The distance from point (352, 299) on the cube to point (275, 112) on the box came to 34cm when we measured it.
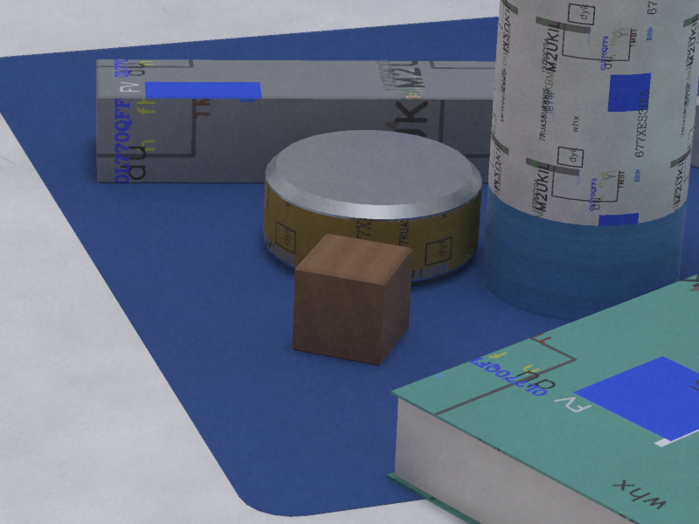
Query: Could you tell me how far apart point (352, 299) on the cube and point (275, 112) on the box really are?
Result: 34cm
